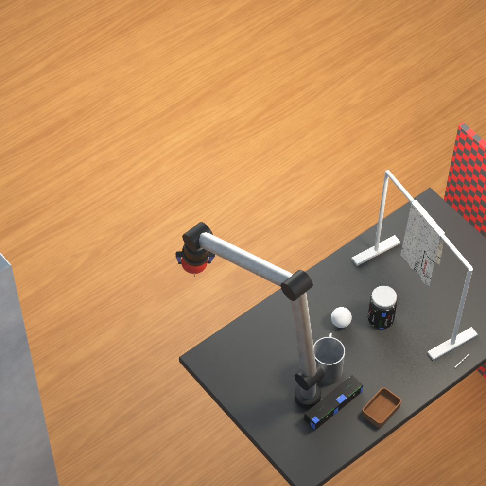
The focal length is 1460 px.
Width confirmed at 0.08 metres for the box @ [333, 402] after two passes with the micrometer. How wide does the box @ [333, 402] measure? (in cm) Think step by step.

Real size = 8.0 cm (your figure)
No estimate is needed, so the answer is 8.0 cm.
